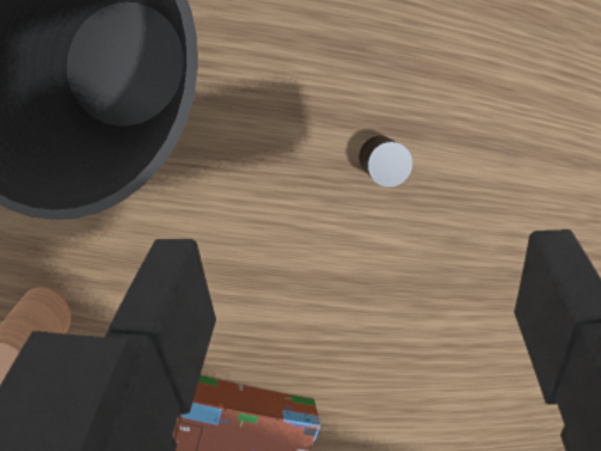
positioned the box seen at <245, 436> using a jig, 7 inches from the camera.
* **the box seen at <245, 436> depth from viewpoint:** 7 inches
